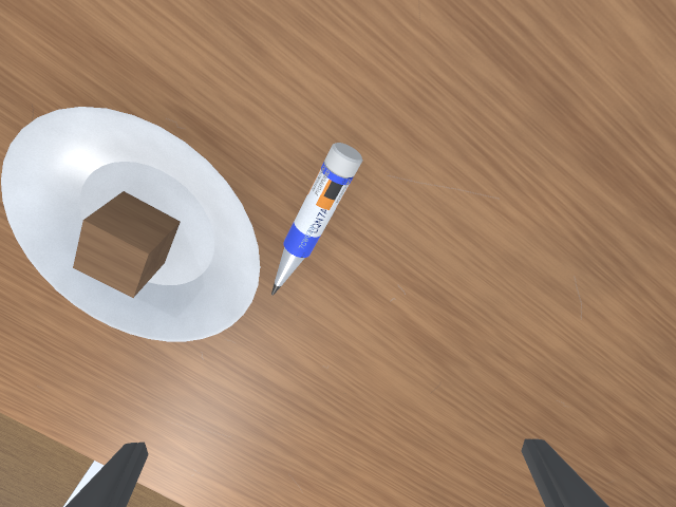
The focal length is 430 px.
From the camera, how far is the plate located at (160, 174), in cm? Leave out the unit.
22.6
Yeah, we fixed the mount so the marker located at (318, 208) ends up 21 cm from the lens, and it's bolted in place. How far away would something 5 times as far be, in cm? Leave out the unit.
105
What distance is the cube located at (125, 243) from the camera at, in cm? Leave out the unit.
21.2
